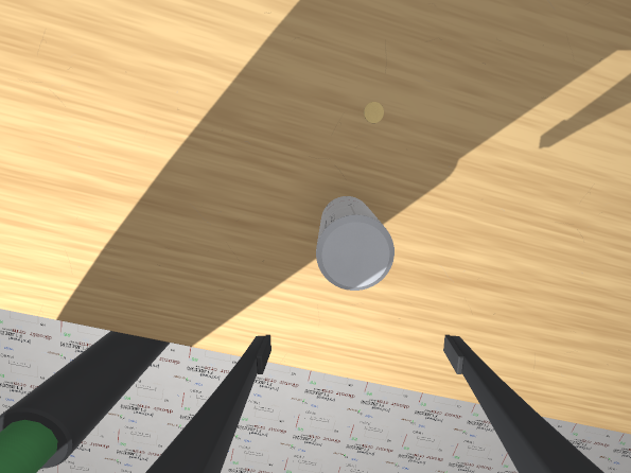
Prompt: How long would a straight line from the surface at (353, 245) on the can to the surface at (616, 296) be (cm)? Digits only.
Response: 35.9

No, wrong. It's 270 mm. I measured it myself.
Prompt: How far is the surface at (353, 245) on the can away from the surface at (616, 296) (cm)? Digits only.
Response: 27

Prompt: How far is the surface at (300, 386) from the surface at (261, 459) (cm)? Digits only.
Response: 29

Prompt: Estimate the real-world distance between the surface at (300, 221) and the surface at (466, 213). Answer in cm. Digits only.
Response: 13.3

